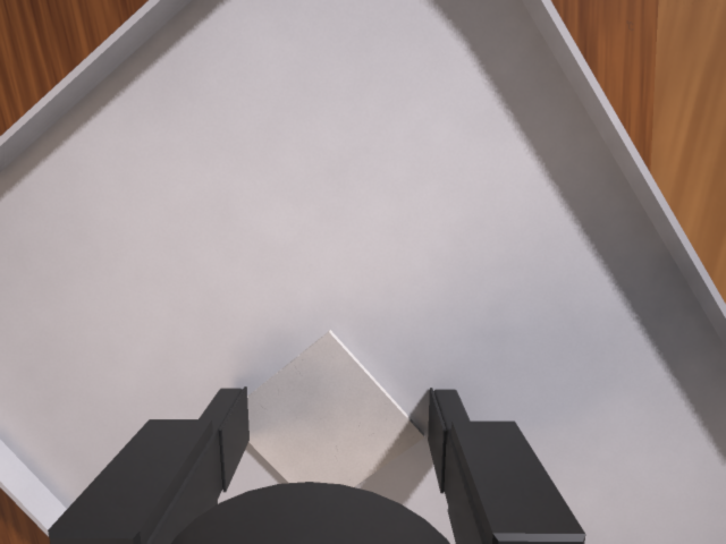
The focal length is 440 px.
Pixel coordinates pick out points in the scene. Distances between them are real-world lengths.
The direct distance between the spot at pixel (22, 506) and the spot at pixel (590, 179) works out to 0.251m.
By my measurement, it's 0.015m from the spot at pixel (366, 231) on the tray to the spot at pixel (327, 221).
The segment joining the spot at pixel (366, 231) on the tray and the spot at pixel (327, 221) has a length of 0.015m.
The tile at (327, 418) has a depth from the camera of 0.177m.
